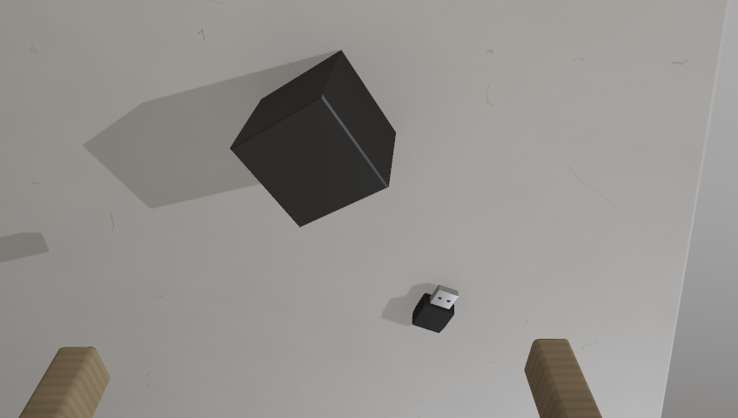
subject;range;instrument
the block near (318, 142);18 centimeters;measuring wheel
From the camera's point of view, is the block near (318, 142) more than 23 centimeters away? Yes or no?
No

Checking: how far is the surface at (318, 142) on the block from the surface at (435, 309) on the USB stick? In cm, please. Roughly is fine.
14 centimeters

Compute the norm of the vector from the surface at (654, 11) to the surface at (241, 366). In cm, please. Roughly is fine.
32 centimeters

